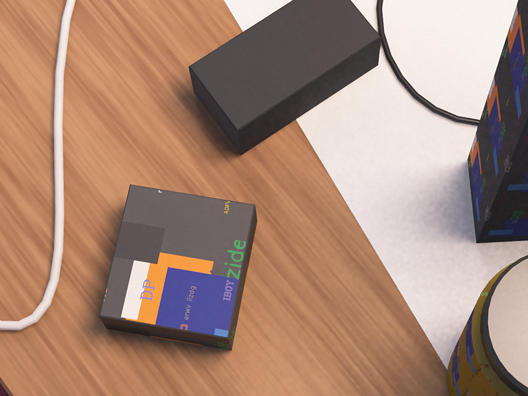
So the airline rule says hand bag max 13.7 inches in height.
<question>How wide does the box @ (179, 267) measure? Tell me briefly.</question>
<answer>Just about 3 inches.</answer>
